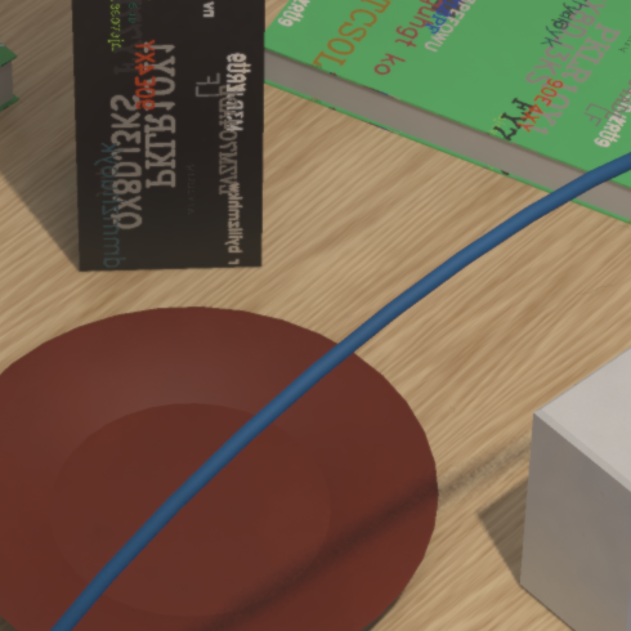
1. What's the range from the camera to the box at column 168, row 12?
approximately 1.76 m
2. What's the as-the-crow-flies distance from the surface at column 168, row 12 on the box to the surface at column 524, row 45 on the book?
approximately 0.22 m
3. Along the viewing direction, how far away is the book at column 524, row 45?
approximately 1.93 m
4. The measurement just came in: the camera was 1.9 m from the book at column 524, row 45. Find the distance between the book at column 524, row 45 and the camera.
1.9 m
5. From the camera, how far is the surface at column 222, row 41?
approximately 1.75 m
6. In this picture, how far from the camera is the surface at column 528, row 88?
approximately 1.88 m
